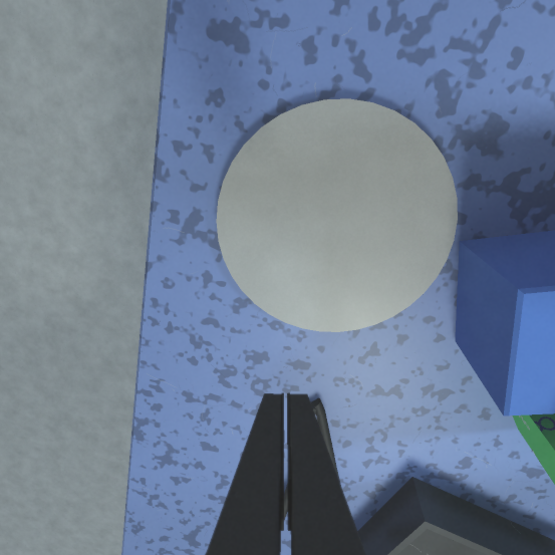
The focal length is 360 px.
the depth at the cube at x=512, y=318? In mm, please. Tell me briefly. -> 116 millimeters, roughly.
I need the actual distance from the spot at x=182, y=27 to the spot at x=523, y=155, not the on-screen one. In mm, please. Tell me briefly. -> Looks like 140 millimeters.
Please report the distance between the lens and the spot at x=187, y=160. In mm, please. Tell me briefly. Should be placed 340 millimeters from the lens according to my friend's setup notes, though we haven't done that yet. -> 154 millimeters or so.
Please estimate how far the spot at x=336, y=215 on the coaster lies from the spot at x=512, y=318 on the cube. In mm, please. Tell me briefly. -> About 74 millimeters.
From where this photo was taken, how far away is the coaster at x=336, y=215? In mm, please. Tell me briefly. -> Roughly 153 millimeters.
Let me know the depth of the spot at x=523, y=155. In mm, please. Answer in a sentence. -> It's 141 millimeters away.
